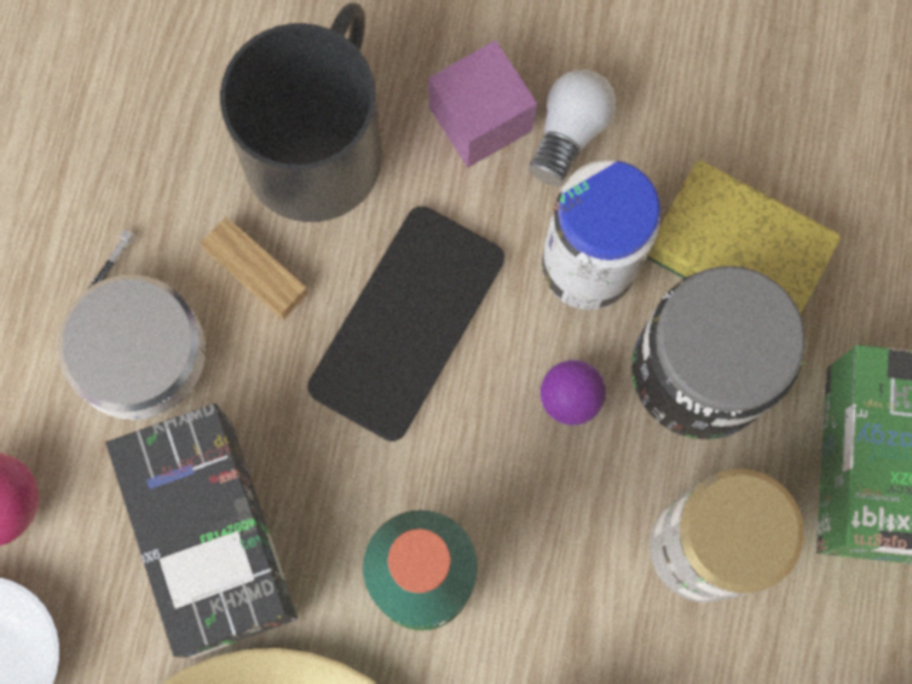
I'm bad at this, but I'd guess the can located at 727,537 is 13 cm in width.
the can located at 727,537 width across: 6.4 cm
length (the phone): 14.2 cm
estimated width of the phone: 6.9 cm
